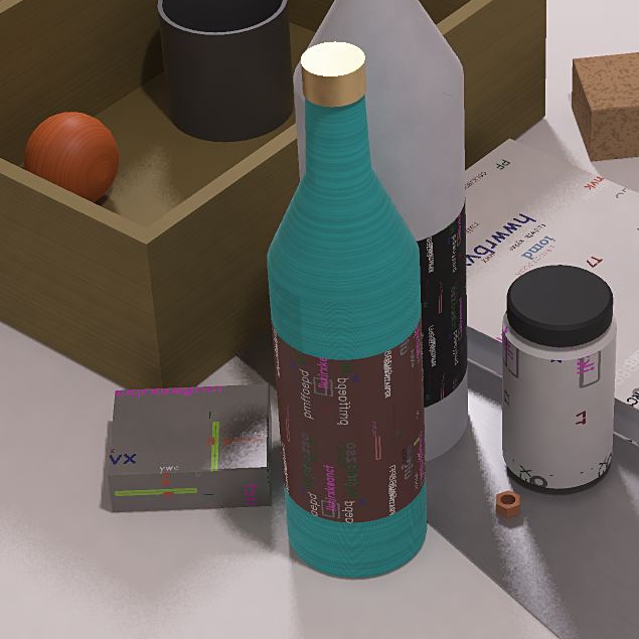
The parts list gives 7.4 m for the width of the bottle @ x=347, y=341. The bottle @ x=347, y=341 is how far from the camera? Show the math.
7.4 m can't be right, so I'll go by the picture.
Physical size ~ 7.4 cm
Edge pixels: (271, 312), (419, 307)
Apparent size = sqrt((419 - 271)**2 + (312 - 307)**2) = 148 px
Focal length ~ 2310 px
Distance from the camera = focal length * physical size / apparent size = 2310 * 7.4 / 148 = 115.5 cm
